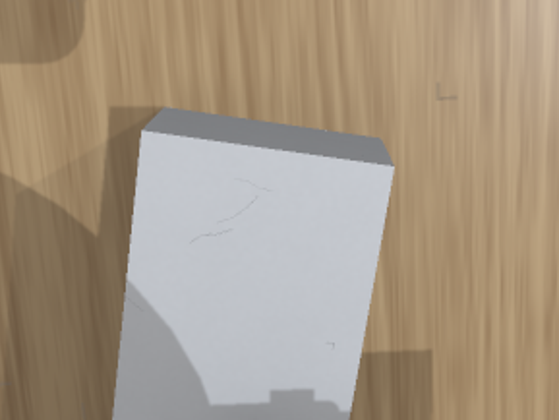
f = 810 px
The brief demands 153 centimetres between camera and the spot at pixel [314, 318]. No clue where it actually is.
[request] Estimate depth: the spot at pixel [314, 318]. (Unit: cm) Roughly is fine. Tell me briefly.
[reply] Along the camera's viewing axis, the spot at pixel [314, 318] is 9 centimetres out.
